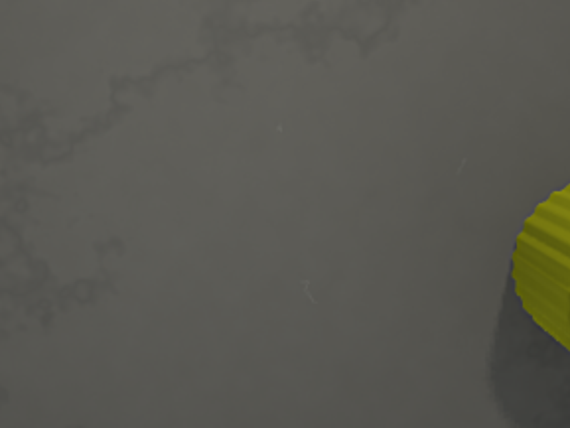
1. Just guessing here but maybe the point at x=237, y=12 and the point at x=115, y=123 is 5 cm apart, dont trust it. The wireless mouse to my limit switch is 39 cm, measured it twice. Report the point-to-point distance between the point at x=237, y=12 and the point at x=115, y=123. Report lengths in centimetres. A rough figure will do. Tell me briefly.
roughly 3 cm
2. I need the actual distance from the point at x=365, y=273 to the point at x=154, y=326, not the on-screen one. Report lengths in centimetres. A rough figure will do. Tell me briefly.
Around 4 cm.
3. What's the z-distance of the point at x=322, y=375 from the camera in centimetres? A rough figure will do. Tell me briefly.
15 cm or so.
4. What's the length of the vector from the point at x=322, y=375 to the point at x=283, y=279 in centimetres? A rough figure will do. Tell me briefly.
approx 2 cm
